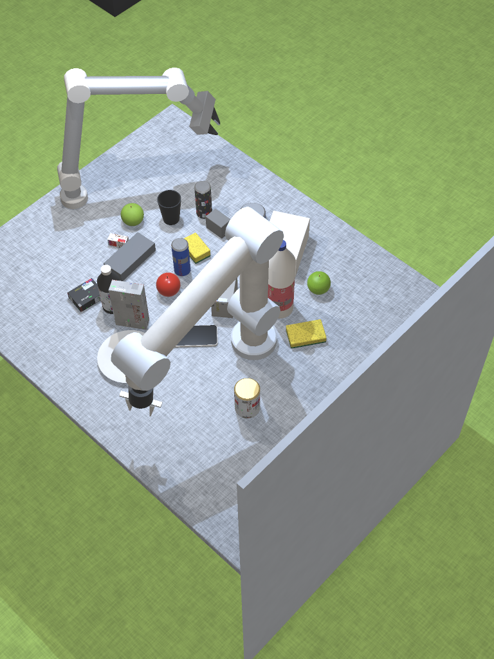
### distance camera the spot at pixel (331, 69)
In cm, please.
480cm

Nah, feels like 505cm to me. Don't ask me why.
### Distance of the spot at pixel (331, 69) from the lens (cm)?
480cm

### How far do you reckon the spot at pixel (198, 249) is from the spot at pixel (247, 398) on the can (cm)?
62cm

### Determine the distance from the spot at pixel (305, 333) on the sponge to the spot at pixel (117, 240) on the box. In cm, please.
70cm

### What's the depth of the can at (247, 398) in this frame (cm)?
280cm

